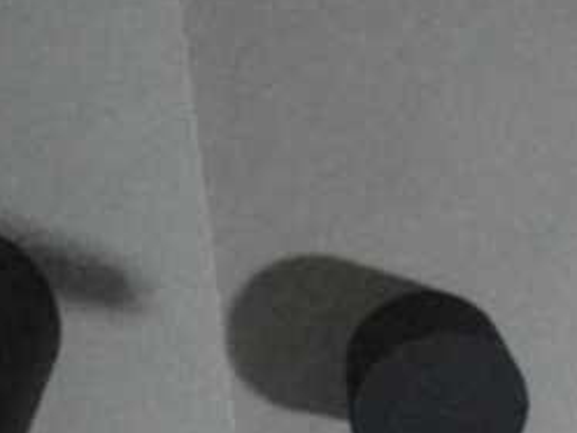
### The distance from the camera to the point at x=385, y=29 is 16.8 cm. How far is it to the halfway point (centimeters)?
8.4 cm

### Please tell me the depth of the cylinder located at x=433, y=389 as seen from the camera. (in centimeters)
16.3 cm

